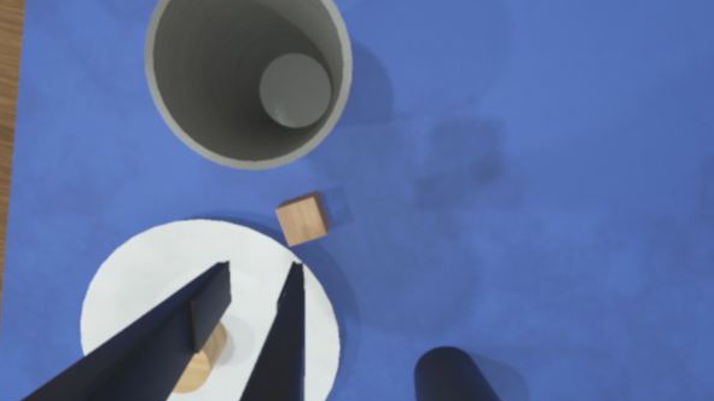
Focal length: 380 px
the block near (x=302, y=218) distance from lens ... 0.24 meters
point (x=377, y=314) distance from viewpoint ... 0.28 meters
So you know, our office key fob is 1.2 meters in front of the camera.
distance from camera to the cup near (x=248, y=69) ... 0.21 meters
